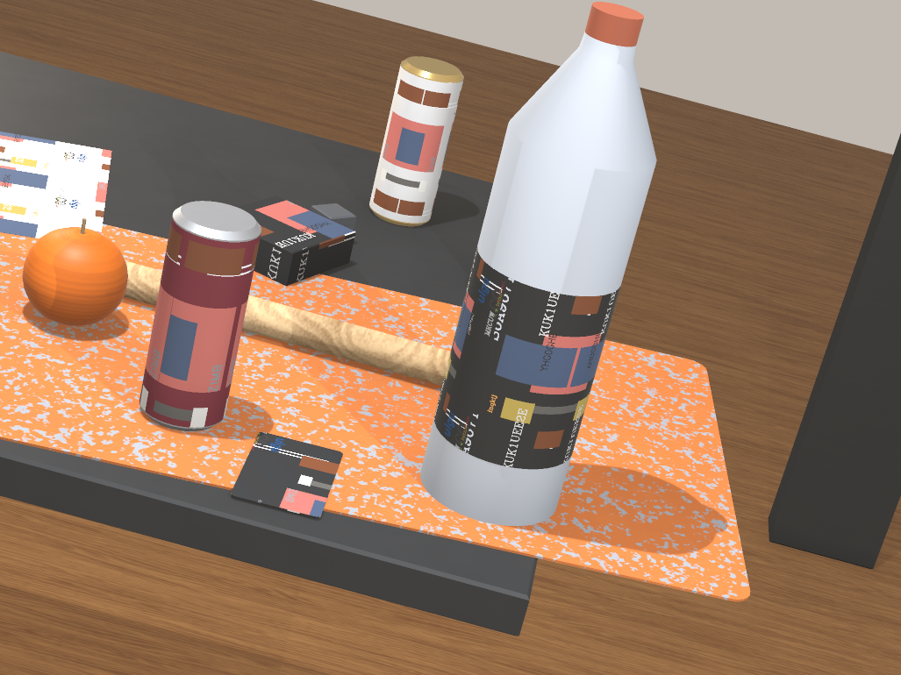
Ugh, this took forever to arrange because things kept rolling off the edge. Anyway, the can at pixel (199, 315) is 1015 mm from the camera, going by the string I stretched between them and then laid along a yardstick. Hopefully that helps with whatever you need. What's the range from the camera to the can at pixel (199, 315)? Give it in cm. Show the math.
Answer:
Distance from the camera = 101.5 cm (as stated)
So the depth is 101.5 cm.
